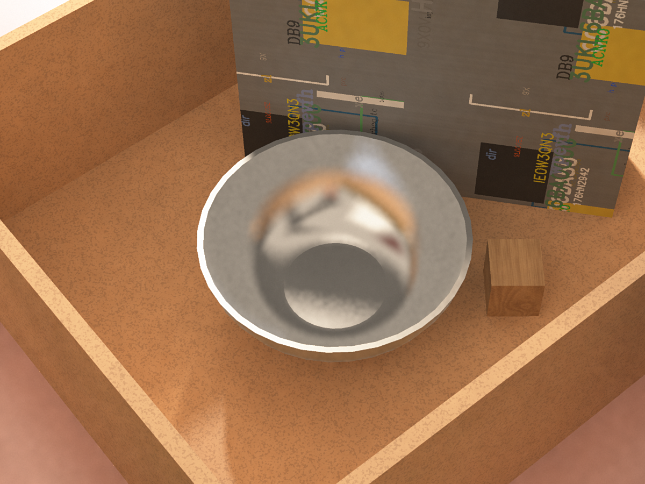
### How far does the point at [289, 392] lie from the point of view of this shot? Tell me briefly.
The point at [289, 392] sits 0.664 metres from the camera.

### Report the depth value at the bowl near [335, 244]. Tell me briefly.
The bowl near [335, 244] has a depth from the camera of 0.713 metres.

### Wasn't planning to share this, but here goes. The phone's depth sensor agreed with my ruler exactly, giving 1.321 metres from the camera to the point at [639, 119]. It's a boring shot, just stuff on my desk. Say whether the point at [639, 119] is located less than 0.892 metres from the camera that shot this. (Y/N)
N.

